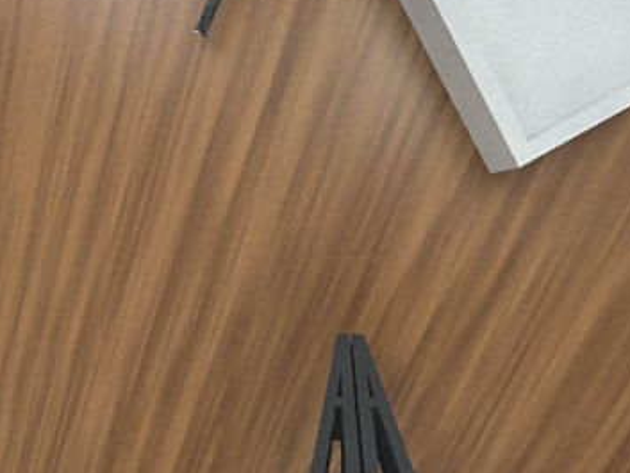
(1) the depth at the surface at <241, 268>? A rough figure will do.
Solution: 5 inches.
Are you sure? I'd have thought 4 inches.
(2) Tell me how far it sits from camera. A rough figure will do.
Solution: 5 inches.
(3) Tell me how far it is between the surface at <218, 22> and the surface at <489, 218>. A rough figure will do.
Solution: 4 inches.
